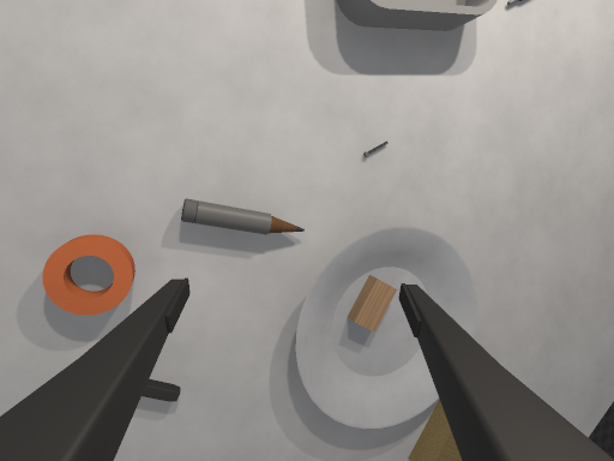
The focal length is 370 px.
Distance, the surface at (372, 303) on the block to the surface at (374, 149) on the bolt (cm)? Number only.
14.7
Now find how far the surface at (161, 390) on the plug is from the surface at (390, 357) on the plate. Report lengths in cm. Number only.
22.5
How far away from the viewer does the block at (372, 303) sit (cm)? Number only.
35.2
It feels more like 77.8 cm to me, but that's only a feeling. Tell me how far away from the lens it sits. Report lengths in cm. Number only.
35.2
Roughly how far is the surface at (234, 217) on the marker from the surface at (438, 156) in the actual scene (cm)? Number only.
22.1
